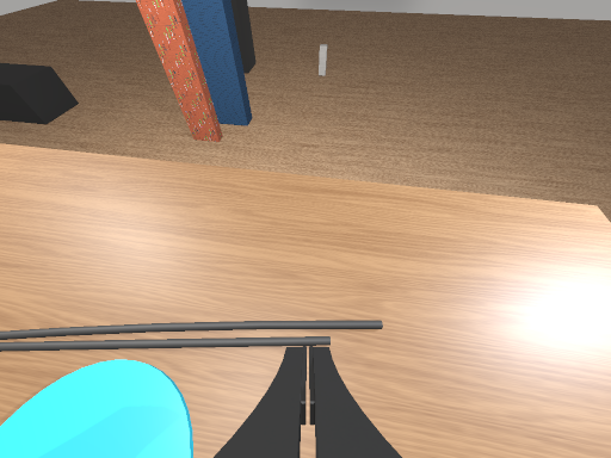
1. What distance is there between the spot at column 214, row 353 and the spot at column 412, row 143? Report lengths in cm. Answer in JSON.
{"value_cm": 151.1}
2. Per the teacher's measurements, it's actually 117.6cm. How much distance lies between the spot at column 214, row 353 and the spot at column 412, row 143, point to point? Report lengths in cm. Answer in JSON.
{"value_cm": 117.6}
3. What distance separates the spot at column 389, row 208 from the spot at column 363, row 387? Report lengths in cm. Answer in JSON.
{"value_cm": 10.9}
